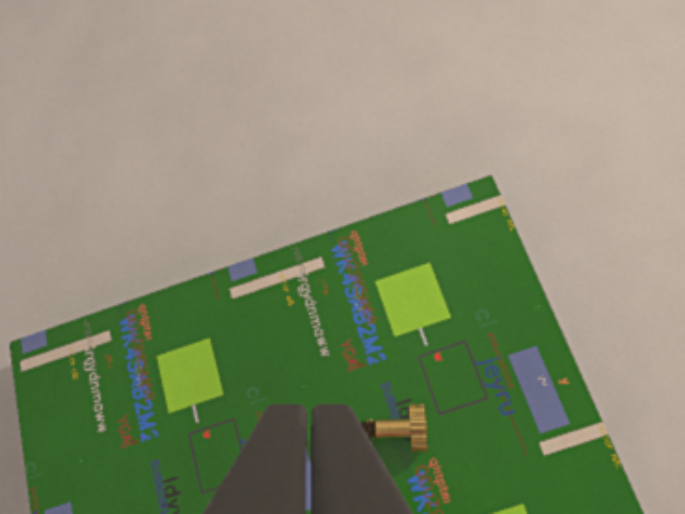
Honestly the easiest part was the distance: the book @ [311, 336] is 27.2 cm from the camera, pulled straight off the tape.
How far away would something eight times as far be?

That comes to 217.6 cm.

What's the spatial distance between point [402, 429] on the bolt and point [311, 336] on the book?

It comes to 4.5 cm.

